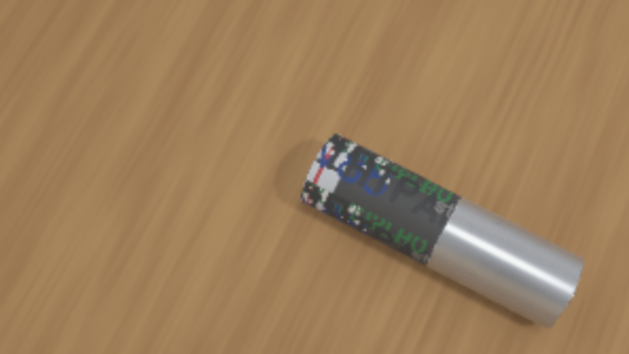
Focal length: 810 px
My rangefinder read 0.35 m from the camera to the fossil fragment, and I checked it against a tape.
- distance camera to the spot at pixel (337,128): 0.21 m
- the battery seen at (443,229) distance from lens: 0.18 m
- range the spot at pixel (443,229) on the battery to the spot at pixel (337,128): 0.04 m
